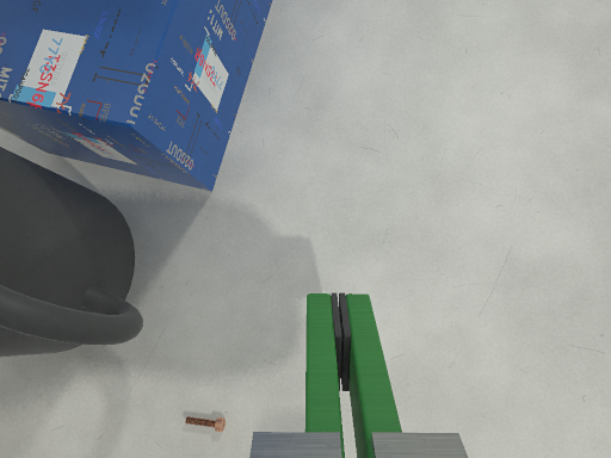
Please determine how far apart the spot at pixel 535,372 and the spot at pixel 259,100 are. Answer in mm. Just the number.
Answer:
171
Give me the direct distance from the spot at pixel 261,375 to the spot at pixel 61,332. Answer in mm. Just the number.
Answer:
91
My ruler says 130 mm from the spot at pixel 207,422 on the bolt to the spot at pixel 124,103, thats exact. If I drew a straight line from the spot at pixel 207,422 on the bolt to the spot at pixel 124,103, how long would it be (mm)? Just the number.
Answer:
130
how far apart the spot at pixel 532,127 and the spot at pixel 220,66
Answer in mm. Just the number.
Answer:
137
